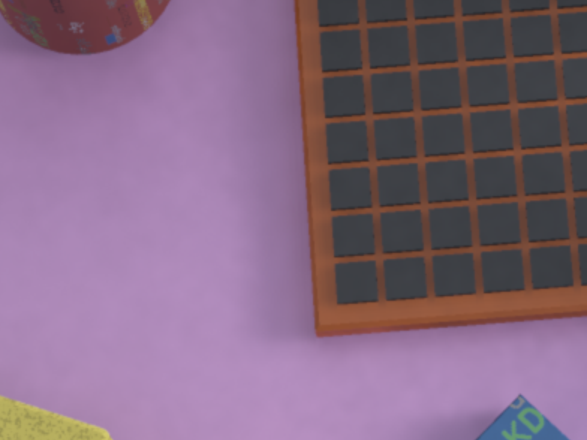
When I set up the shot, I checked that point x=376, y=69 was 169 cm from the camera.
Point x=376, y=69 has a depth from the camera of 169 cm.
